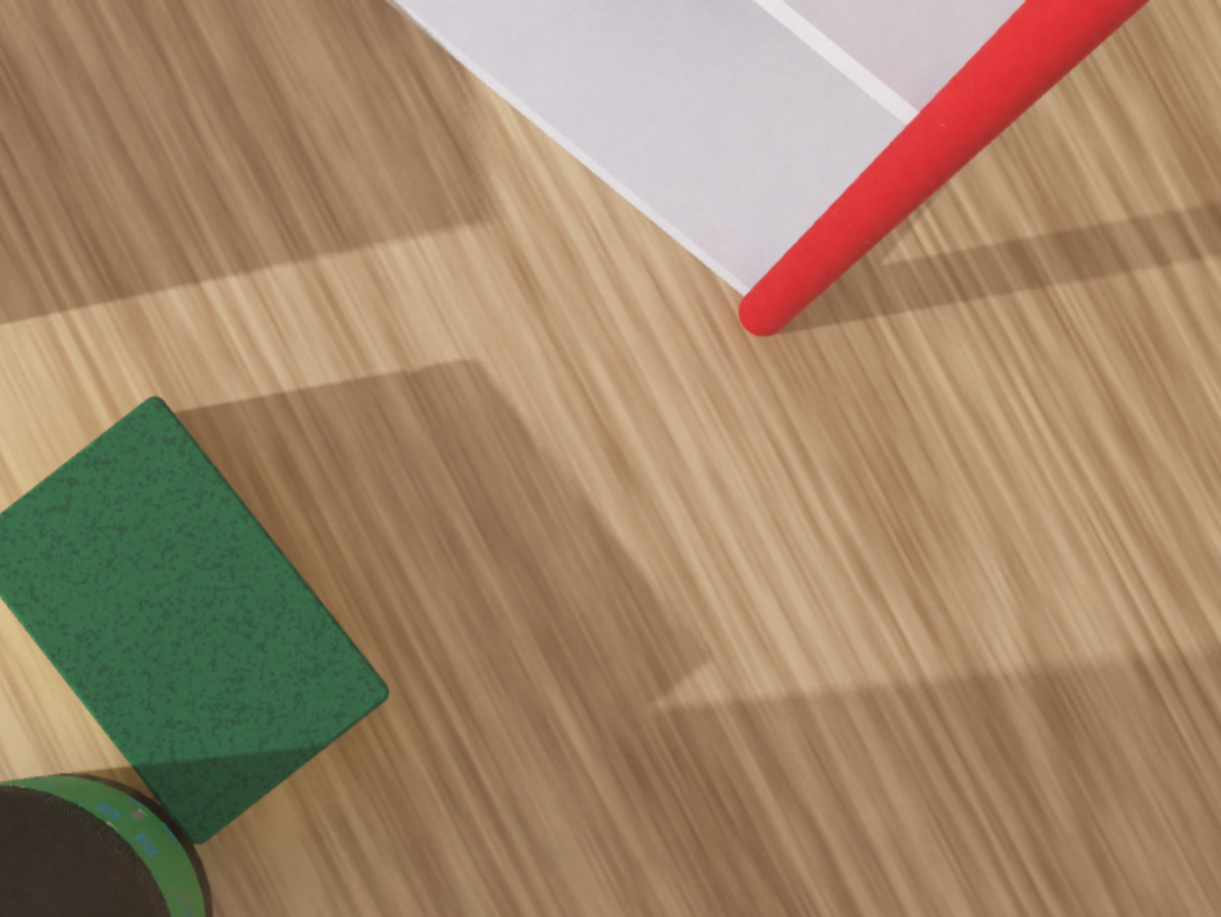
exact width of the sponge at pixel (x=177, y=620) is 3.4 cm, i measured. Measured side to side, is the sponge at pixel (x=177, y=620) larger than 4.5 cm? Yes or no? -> No.
